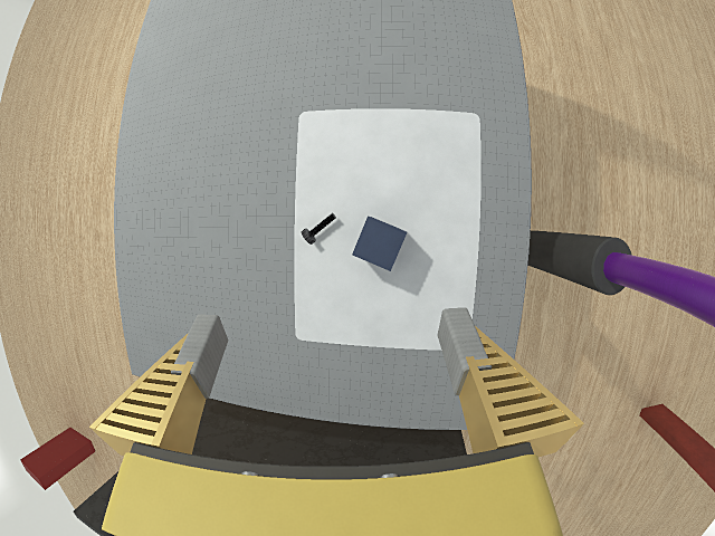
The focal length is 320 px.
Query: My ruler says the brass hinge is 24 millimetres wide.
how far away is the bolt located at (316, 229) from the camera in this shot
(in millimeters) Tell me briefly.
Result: Roughly 430 millimetres from the viewpoint.
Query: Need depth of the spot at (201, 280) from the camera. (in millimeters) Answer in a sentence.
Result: Its depth is about 487 millimetres.
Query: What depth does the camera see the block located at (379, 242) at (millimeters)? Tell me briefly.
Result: 384 millimetres.
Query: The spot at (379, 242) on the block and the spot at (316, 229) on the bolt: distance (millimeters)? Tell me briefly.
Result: 97 millimetres
